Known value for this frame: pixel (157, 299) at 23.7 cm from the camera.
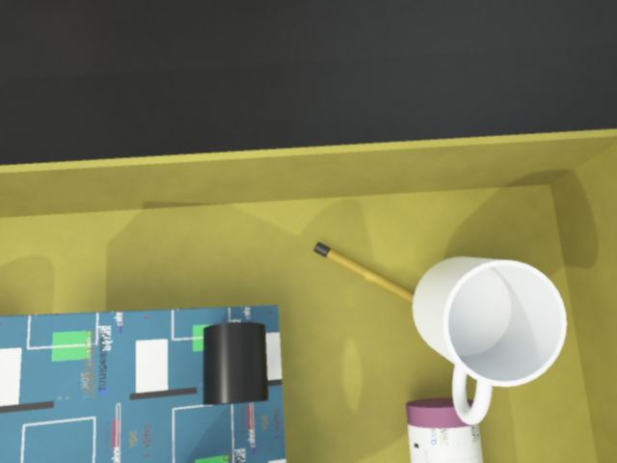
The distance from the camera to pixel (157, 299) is 23.7 cm.
